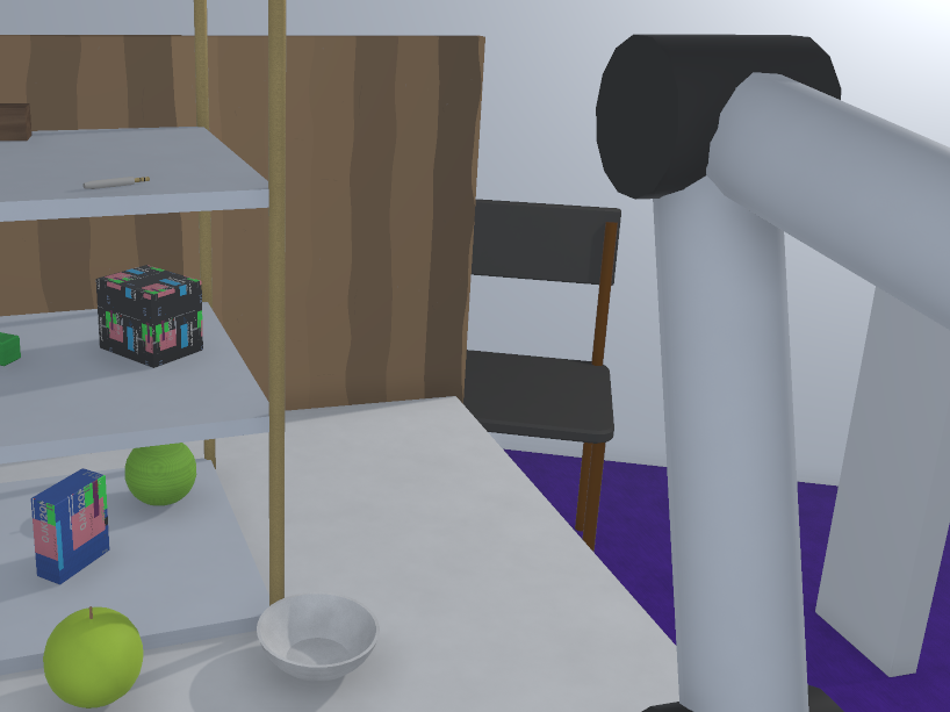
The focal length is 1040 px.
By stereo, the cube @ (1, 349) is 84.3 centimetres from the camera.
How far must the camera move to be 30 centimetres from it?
That comes to 54.3 centimetres.
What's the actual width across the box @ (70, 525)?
The box @ (70, 525) has a width of 6.4 centimetres.
